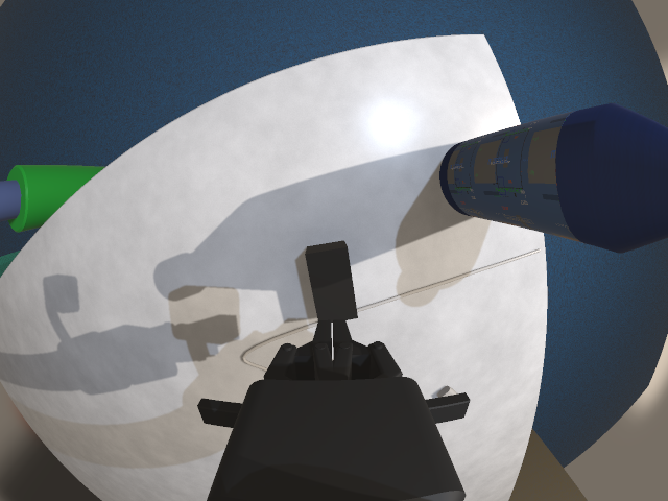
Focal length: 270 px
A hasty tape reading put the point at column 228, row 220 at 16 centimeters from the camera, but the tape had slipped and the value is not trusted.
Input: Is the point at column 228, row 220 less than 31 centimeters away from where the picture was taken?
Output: Yes
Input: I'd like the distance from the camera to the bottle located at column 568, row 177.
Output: 8 centimeters
